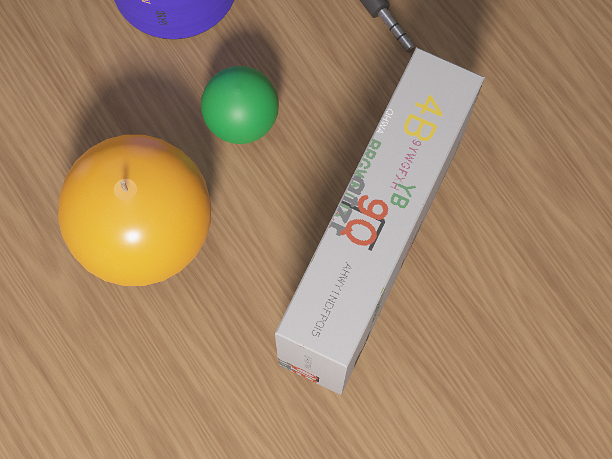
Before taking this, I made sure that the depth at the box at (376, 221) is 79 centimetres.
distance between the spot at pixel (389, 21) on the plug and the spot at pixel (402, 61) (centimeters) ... 3.2
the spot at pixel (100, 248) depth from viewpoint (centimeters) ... 82.9
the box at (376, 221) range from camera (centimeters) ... 79
